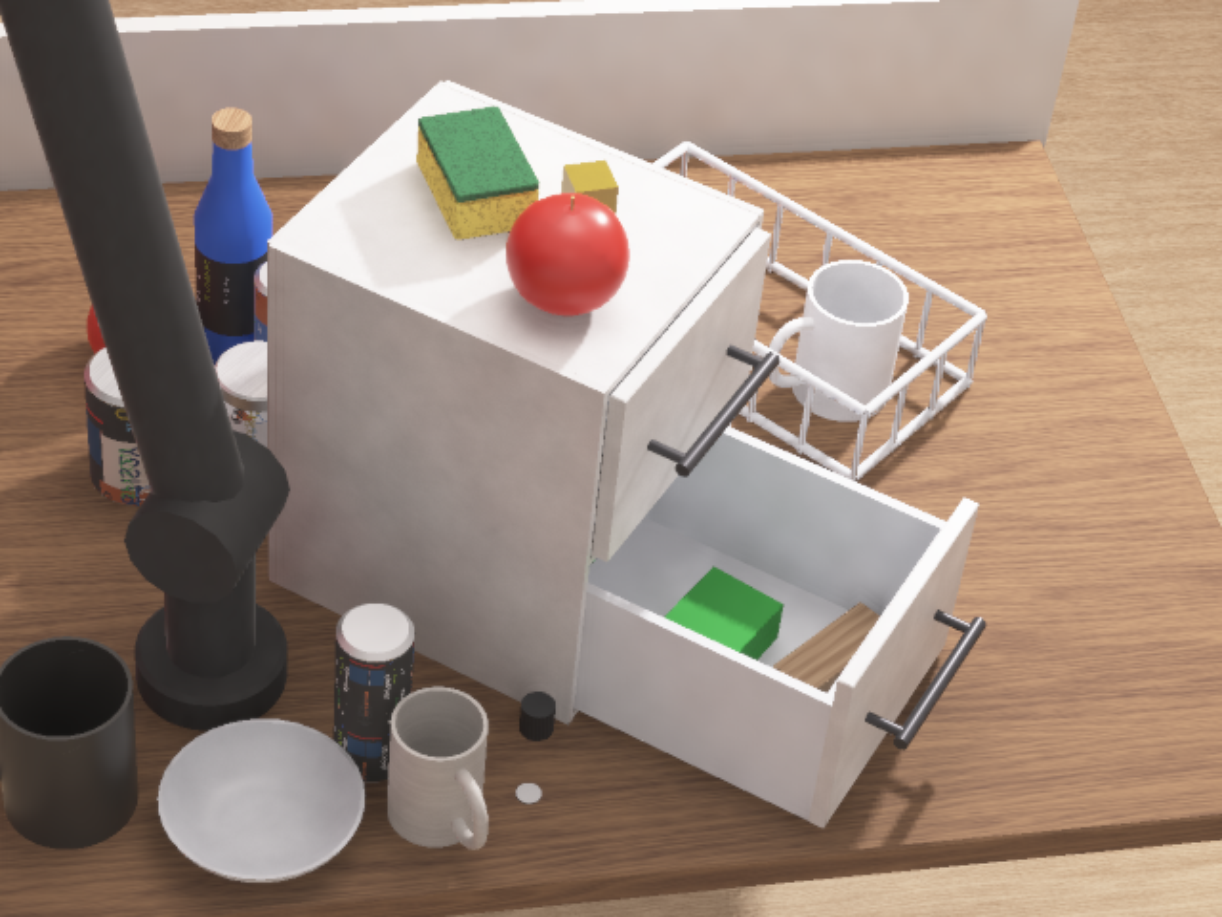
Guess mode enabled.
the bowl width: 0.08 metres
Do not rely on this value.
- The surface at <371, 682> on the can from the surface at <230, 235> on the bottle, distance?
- 0.44 metres.
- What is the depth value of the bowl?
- 1.95 metres.
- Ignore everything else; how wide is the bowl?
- 0.14 metres.
